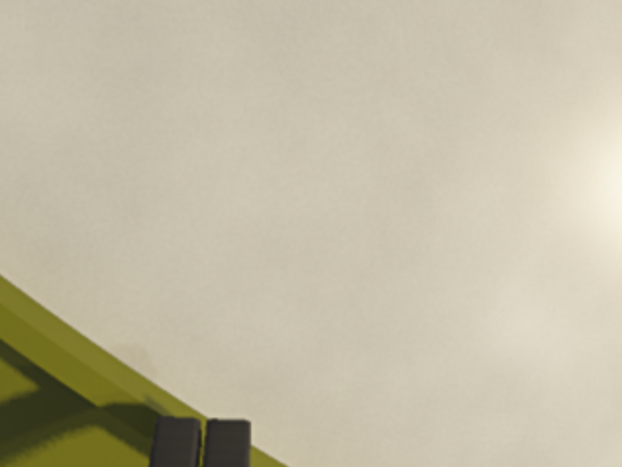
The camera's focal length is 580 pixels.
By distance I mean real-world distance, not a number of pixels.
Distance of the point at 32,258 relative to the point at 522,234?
Approximately 11.2 centimeters.
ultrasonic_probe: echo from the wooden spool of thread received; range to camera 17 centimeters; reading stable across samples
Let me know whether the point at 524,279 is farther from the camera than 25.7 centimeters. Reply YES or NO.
NO.
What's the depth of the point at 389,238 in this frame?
Approximately 12.7 centimeters.
